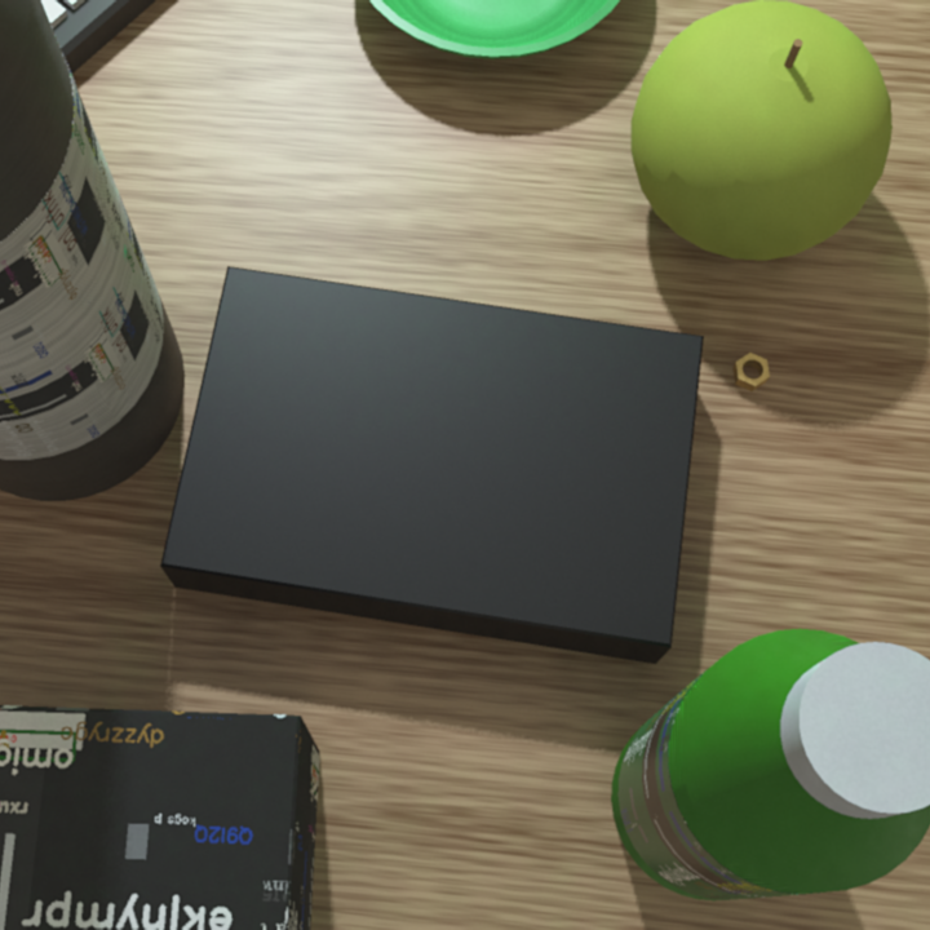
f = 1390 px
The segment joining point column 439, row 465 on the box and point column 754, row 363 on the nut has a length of 110 millimetres.
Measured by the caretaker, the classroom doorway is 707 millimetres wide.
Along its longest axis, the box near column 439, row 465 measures 143 millimetres.
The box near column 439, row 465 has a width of 96 millimetres.
